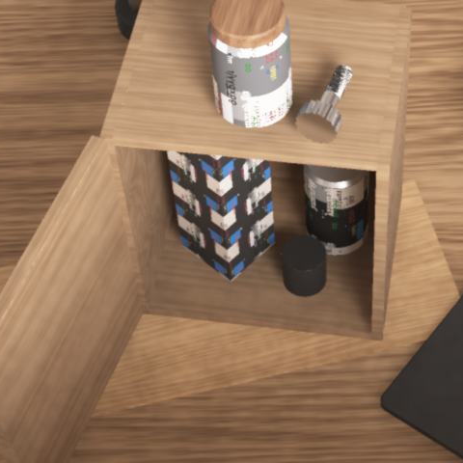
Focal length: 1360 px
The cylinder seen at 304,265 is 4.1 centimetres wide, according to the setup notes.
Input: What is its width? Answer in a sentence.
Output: Measured across, the cylinder seen at 304,265 comes to 4.1 centimetres.
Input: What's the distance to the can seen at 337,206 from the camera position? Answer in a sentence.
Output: The can seen at 337,206 sits 130.6 centimetres from the camera.
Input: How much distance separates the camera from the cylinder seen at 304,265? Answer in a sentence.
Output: In camera coordinates, the cylinder seen at 304,265 has a depth of 131.5 centimetres.
